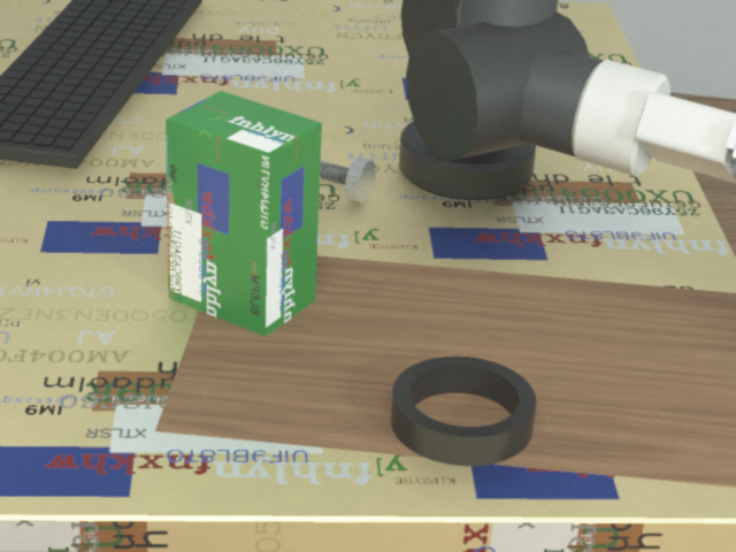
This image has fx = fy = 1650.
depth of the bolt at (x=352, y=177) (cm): 142.2
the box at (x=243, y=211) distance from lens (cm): 120.3
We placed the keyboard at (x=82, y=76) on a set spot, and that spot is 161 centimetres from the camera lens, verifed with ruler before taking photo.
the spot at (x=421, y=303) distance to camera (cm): 129.9
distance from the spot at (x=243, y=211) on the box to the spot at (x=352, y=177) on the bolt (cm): 23.5
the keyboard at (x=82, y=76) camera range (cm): 161
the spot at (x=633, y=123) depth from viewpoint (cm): 112.5
